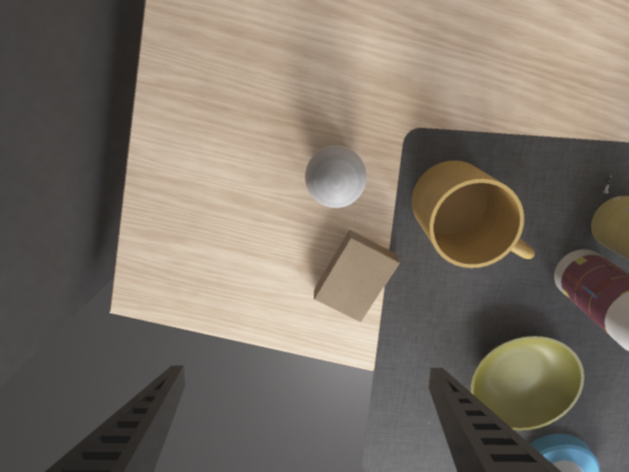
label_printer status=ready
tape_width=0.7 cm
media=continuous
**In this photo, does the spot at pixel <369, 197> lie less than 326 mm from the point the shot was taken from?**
no

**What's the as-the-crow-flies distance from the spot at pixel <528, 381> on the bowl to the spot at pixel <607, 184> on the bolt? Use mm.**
230 mm

